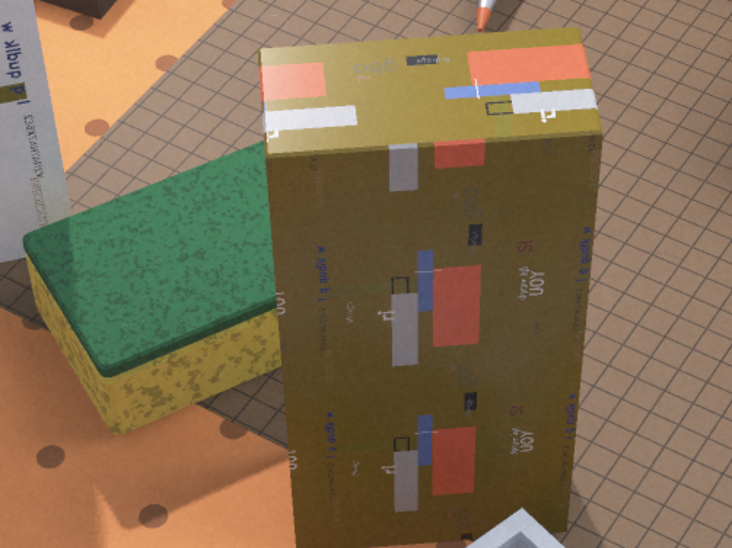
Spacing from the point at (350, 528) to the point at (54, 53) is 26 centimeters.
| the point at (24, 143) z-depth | 69.9 centimeters |
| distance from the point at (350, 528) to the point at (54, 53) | 26 centimeters |
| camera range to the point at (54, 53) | 81.1 centimeters |
